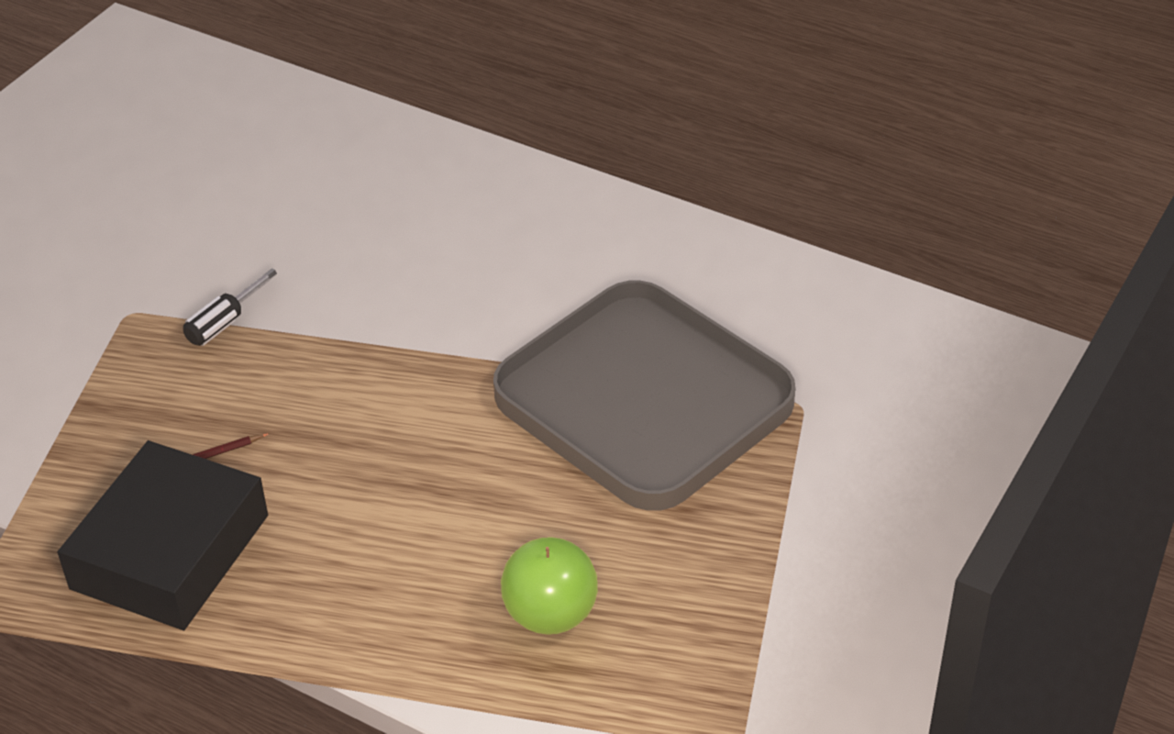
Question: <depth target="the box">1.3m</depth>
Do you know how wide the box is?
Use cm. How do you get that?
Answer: Distance from the camera = 130.0 cm (as stated)
Endpoints: (106, 491), (223, 575)
Span in pixels = √((223 - 106)² + (575 - 491)²) = 144 px
Focal length ≈ 1970 px
Actual span = distance from the camera · span in pixels / focal length = 130.0 · 144 / 1970 = 9.5 cm
